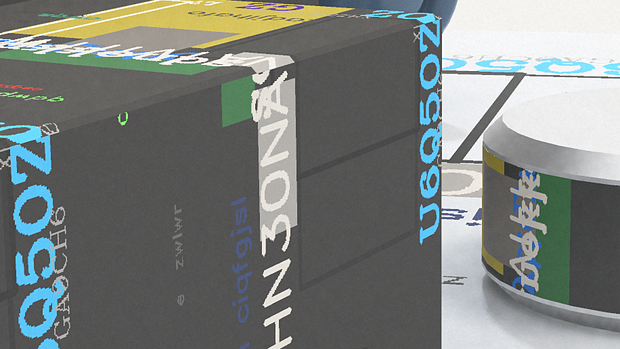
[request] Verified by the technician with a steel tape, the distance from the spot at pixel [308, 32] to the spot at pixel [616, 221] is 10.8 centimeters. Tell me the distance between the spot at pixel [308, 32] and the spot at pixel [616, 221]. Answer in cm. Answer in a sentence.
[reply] The direct distance between the spot at pixel [308, 32] and the spot at pixel [616, 221] works out to 10.8 centimeters.
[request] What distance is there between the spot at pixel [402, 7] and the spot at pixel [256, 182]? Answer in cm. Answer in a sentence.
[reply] A string stretched from the spot at pixel [402, 7] to the spot at pixel [256, 182] would measure 34.6 centimeters.
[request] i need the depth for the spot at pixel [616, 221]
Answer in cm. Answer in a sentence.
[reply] Measured from the camera, the spot at pixel [616, 221] is 34.4 centimeters away.
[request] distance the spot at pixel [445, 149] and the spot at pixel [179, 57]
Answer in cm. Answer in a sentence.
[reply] Taking depth into account, the spot at pixel [445, 149] and the spot at pixel [179, 57] are 28.4 centimeters apart.
